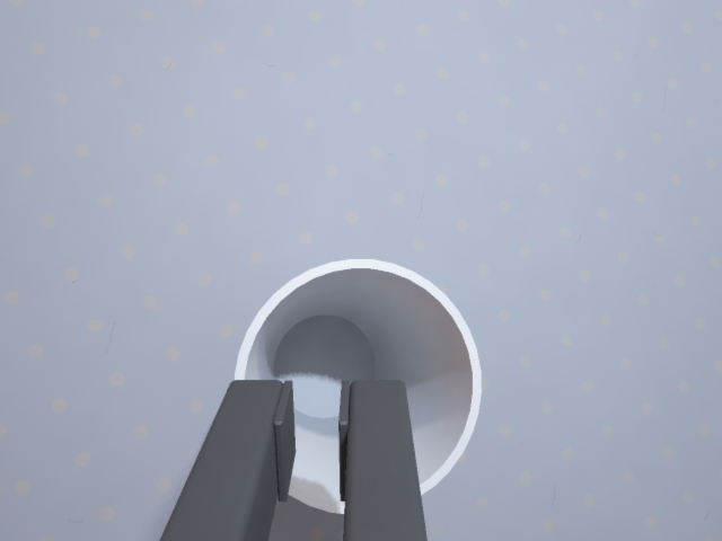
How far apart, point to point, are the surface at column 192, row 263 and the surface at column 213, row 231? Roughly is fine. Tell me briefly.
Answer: About 2 cm apart.
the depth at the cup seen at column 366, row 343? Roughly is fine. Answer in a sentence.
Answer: The camera is 28 cm from the cup seen at column 366, row 343.
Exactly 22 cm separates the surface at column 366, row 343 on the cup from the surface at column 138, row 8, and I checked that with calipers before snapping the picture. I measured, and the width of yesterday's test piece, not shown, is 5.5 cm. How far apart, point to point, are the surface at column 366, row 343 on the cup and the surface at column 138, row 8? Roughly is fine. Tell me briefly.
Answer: I'll go with the given 22 cm.
